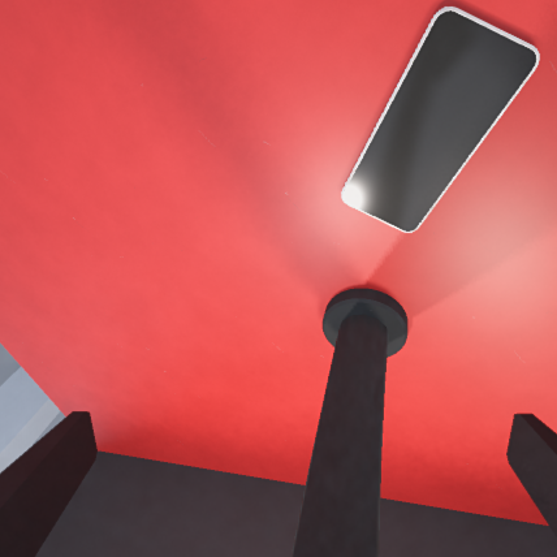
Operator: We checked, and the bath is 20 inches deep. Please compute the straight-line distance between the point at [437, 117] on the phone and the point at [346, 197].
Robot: approximately 3.6 inches
